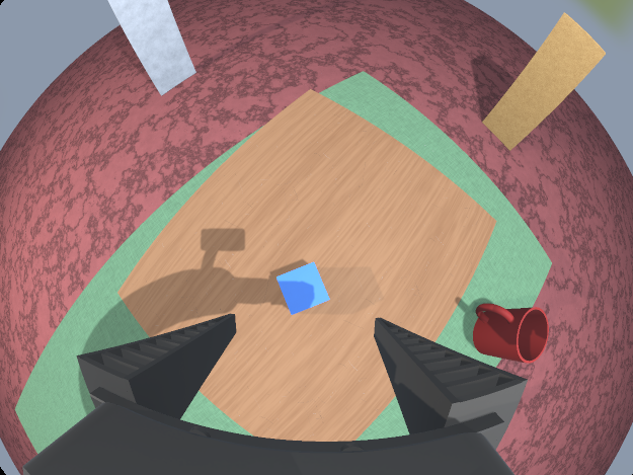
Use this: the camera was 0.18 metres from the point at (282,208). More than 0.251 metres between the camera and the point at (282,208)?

Nope

